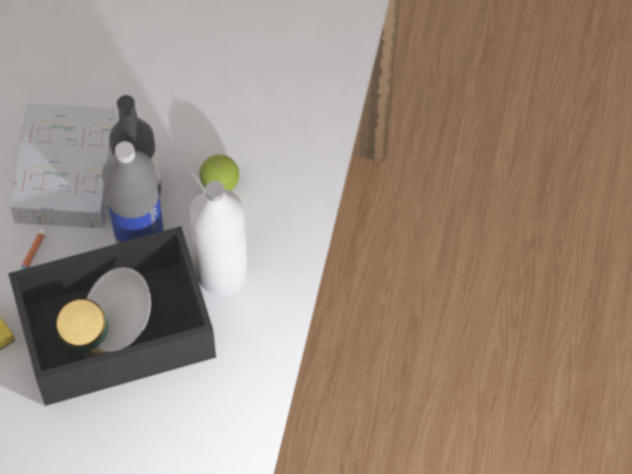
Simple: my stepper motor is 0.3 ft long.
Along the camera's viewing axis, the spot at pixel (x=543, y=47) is 14 ft out.
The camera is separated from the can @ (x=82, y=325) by 10 ft.
